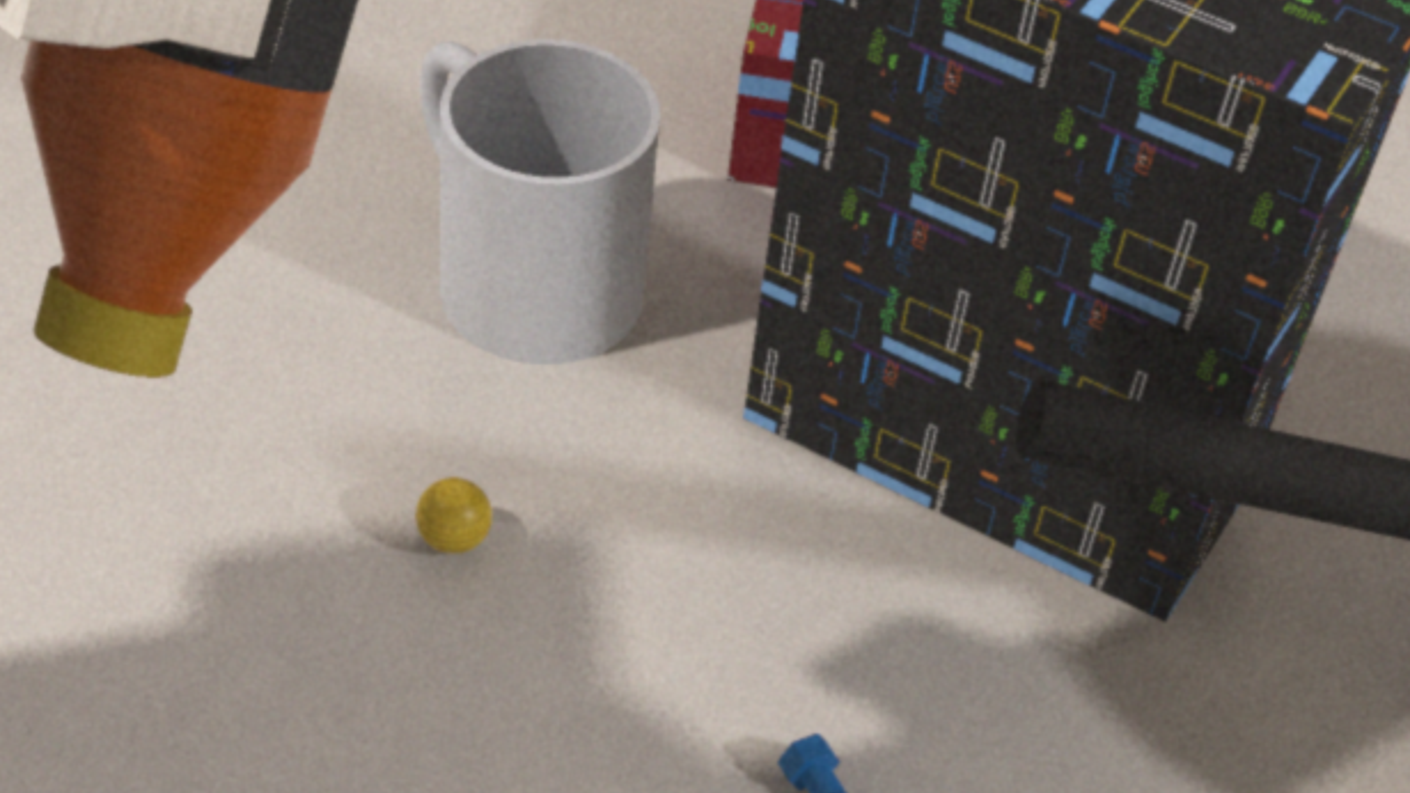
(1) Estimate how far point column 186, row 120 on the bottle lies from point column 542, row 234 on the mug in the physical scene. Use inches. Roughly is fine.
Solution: The distance is about 14 inches.
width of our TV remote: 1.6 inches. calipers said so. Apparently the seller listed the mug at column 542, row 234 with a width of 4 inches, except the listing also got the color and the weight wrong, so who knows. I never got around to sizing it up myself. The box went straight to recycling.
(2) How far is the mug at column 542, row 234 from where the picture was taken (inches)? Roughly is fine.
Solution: The camera is 32 inches from the mug at column 542, row 234.
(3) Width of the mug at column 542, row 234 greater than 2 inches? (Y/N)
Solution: Y
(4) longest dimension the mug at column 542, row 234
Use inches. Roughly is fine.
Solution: My estimate is 4 inches.
